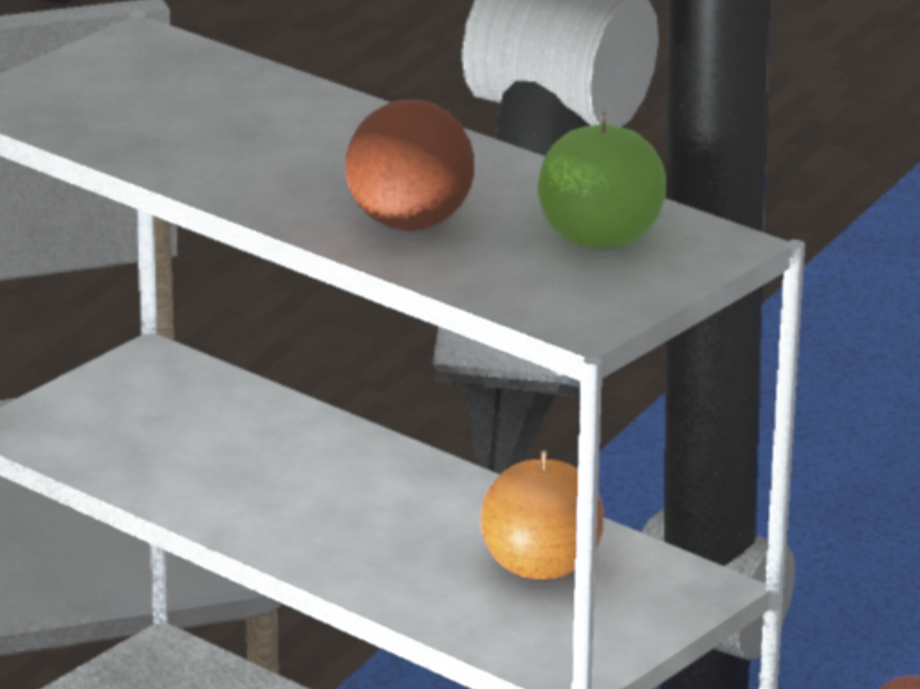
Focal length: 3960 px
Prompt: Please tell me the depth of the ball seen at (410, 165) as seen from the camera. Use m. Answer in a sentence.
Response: It's 2 meters away.

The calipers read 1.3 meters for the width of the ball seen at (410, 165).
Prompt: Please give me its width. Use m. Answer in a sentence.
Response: That 1.3 meters doesn't fit this picture. I'd estimate 0.06 meters.

